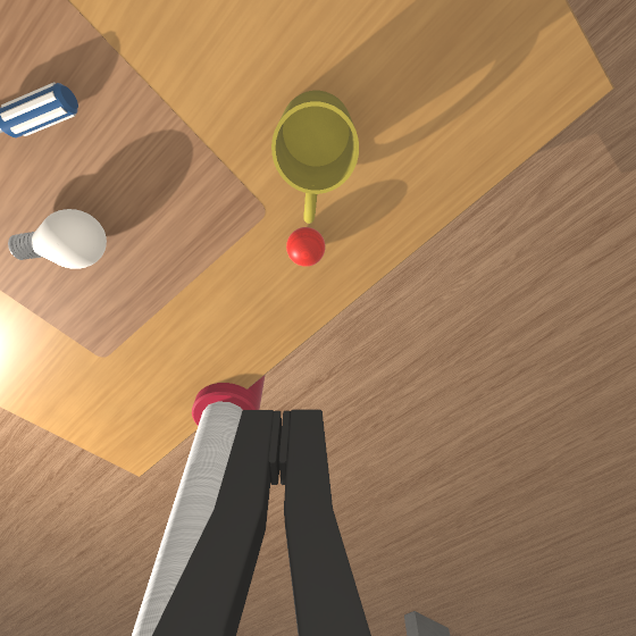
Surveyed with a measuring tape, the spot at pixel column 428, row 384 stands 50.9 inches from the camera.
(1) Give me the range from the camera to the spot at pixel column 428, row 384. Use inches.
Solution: 50.9
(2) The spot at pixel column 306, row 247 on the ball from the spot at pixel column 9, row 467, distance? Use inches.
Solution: 68
